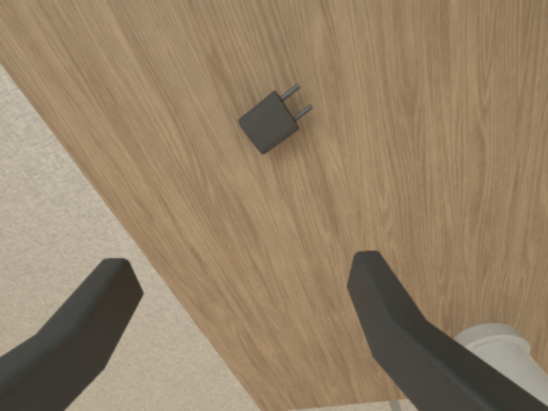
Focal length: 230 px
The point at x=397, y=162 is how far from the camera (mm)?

~224 mm

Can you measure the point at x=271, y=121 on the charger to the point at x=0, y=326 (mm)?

~2888 mm

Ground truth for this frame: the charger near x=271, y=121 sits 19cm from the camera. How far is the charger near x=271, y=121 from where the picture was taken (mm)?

190 mm

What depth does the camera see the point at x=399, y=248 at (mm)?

~270 mm

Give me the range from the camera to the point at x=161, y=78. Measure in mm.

~202 mm

